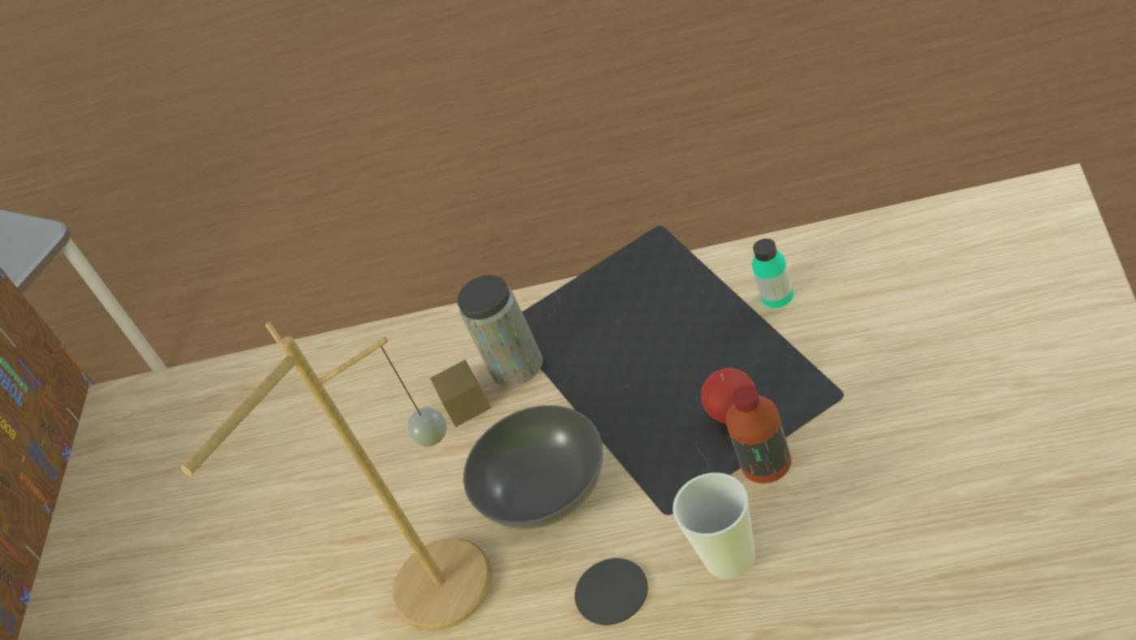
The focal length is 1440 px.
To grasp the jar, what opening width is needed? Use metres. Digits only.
0.07
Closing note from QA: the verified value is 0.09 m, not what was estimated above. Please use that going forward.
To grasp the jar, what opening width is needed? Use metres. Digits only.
0.09
